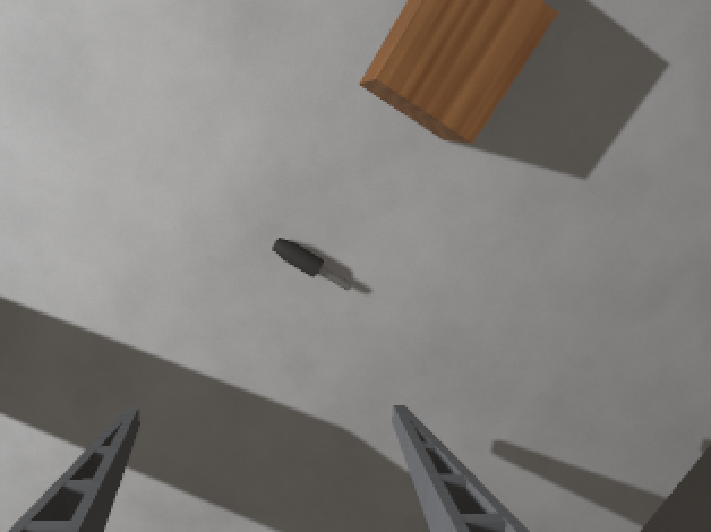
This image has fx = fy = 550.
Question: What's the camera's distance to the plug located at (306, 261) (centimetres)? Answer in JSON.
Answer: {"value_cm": 25.3}

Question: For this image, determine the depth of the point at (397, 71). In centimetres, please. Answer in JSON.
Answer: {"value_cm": 21.6}

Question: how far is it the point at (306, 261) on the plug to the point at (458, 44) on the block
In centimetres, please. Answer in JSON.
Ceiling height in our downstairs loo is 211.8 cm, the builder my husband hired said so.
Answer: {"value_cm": 10.5}

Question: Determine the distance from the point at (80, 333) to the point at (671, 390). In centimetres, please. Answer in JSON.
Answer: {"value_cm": 30.9}

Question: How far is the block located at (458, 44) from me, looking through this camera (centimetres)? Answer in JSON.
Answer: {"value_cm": 21.8}

